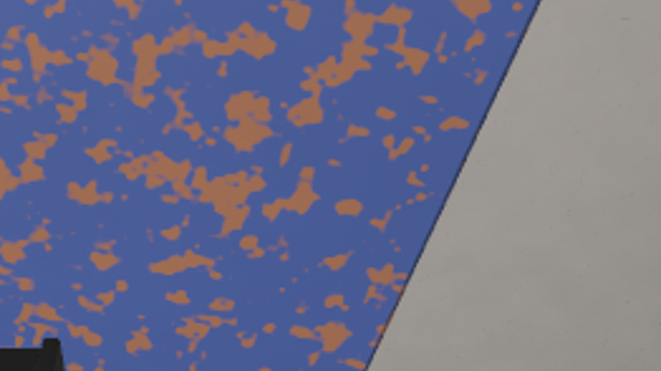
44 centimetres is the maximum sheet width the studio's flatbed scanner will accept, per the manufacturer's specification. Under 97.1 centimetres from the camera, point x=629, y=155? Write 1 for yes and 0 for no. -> 0
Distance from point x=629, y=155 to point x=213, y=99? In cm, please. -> 104.4 centimetres
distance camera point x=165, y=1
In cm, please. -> 26.3 centimetres
